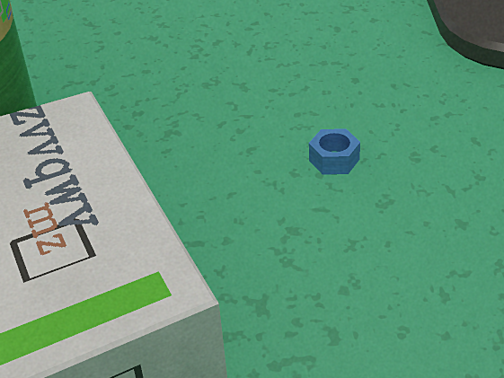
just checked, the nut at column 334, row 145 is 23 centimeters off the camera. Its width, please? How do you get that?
Distance = 23.0 cm (your figure)
Edge pixels: (309, 152), (359, 152)
Size in pixels = 359 - 309 = 50 px
Focal length ≈ 780 px
Real size = distance · size in pixels / focal length = 23.0 · 50 / 780 = 1.5 cm
